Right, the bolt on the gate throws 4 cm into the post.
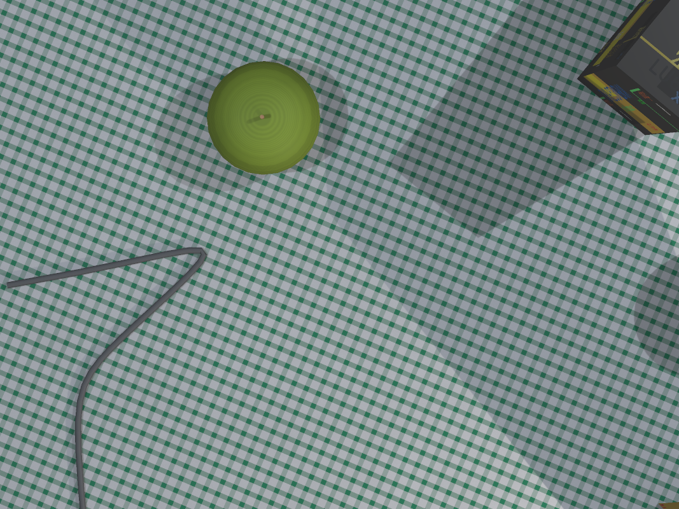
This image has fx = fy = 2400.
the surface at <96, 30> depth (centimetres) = 157
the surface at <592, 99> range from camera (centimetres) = 158
